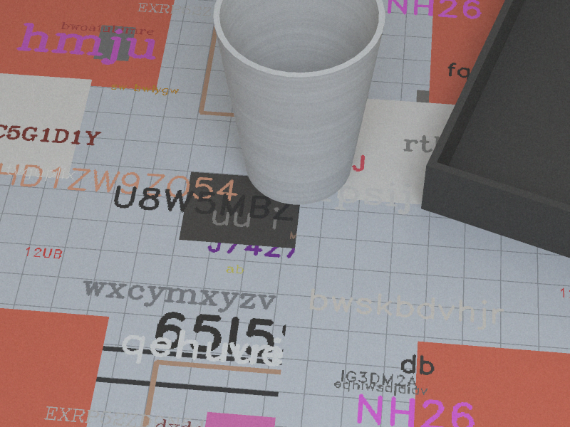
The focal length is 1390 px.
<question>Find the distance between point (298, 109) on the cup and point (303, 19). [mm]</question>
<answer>74</answer>
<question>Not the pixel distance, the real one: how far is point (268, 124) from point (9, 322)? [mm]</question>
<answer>166</answer>
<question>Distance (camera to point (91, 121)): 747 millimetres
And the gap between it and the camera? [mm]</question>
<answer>747</answer>
